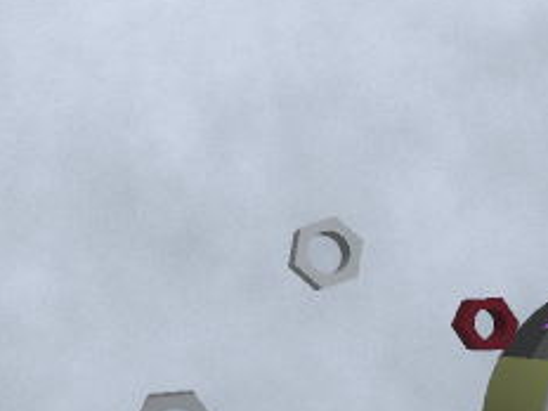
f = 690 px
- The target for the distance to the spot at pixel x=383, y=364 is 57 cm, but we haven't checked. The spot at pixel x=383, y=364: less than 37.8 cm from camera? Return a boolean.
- True
